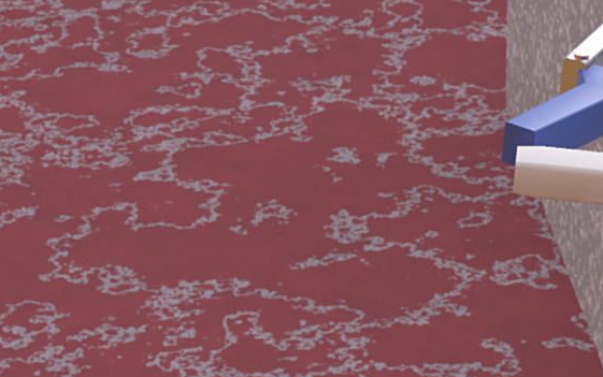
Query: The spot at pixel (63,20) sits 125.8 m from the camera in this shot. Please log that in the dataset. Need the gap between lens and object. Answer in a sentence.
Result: About 125.8 inches, going by the photo. Is 125.8 m a typo?
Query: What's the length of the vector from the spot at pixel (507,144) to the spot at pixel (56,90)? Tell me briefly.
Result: Around 93.6 inches, point to point.
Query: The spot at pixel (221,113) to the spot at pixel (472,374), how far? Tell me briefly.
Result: Just about 27.9 inches.
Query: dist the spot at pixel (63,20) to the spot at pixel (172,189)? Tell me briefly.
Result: About 22.4 inches.
